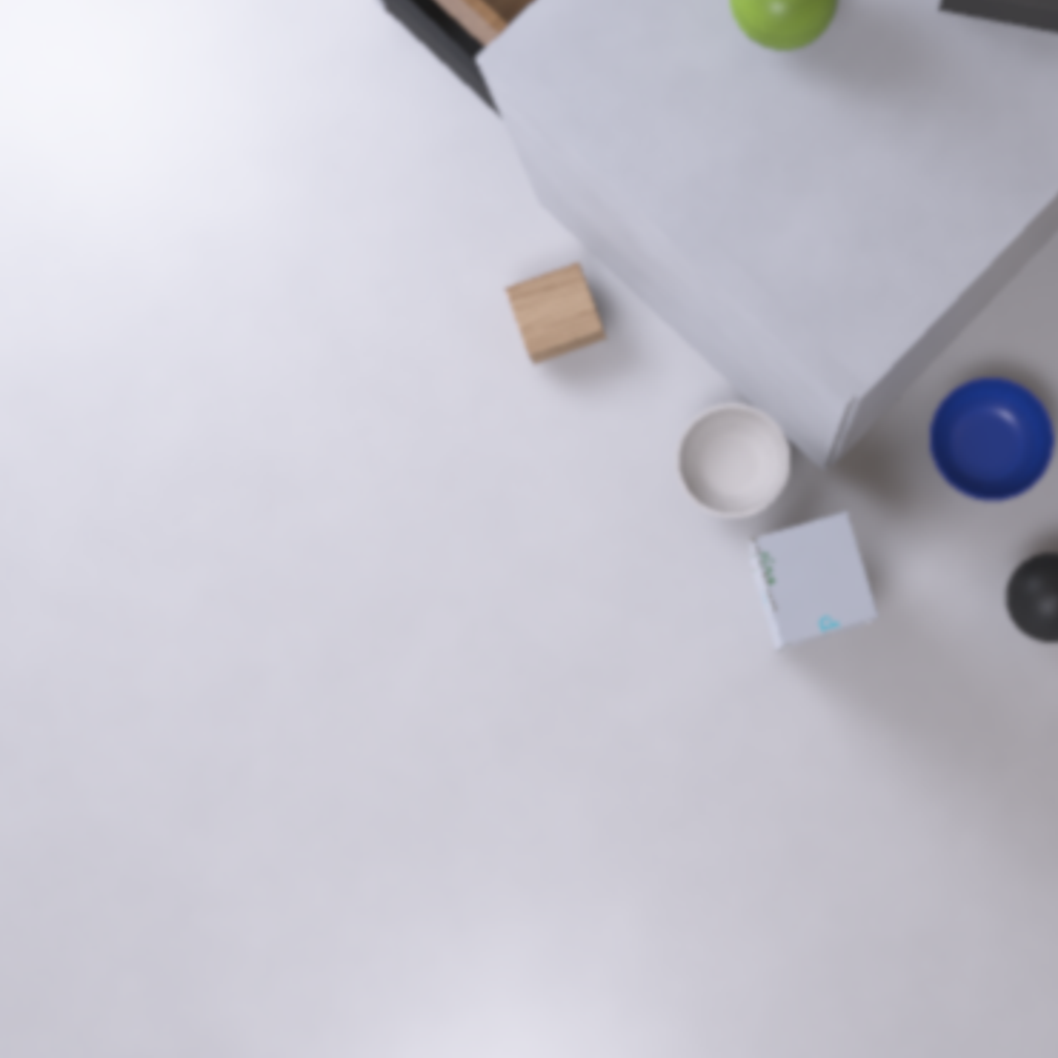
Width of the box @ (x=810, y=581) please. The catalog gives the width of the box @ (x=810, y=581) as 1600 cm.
Roughly 6.5 cm. The 1600 cm figure must have the wrong number or unit.
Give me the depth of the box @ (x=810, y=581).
About 107.3 cm.
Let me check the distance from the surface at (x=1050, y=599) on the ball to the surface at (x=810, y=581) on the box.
About 22.1 cm.
